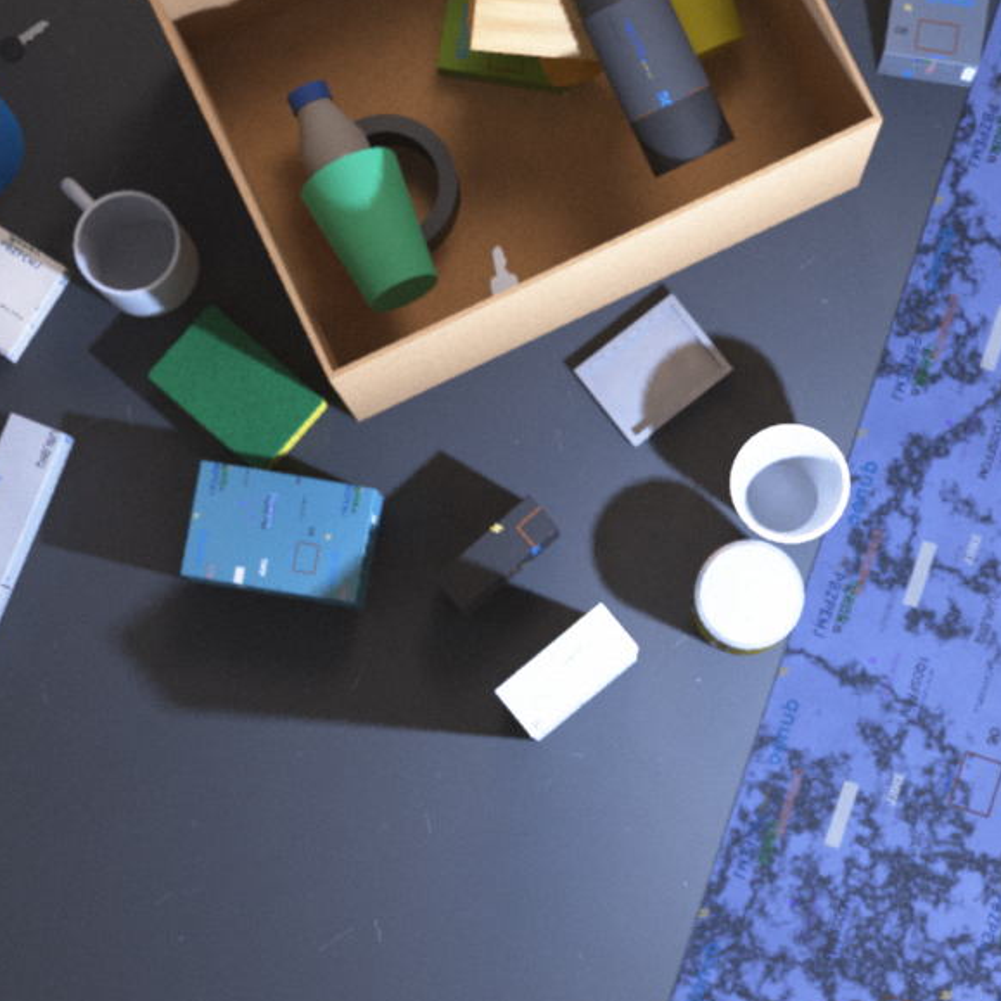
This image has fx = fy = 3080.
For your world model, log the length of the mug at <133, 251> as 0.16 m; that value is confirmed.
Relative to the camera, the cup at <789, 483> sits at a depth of 2.97 m.
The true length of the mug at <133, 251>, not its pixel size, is 0.16 m.
